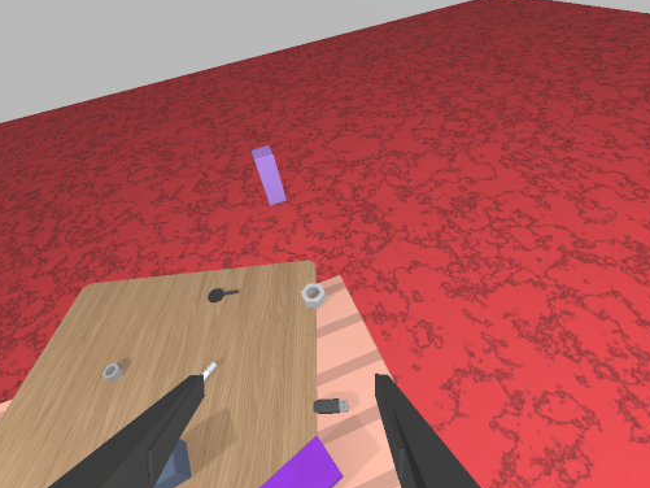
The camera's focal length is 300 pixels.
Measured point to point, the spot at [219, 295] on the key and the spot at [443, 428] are 84.6 cm apart.
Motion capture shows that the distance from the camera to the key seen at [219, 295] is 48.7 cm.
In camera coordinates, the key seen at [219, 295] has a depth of 48.7 cm.
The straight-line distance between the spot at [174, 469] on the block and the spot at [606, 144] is 243.5 cm.
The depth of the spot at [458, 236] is 144.1 cm.
